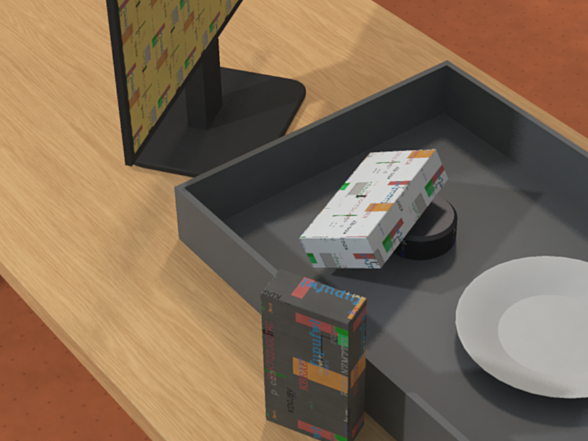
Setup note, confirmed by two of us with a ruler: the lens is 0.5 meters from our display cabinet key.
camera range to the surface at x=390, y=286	1.6 meters
